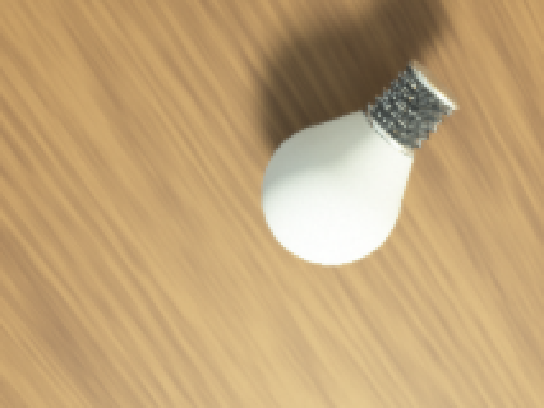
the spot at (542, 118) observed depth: 23.3 centimeters
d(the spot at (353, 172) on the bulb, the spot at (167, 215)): 5.1 centimeters
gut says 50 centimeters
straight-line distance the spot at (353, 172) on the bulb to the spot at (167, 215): 5.1 centimeters
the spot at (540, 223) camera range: 24.2 centimeters
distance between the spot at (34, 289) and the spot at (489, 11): 11.7 centimeters
